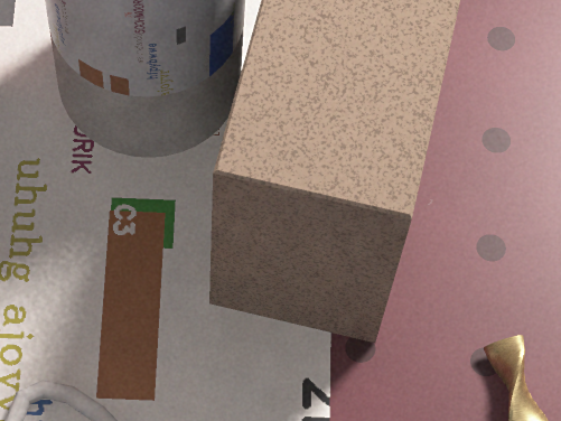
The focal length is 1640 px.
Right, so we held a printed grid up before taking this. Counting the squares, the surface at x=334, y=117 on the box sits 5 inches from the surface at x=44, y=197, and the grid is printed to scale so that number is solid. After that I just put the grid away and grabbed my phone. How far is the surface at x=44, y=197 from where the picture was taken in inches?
20.5
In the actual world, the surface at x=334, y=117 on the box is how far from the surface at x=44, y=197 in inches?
5
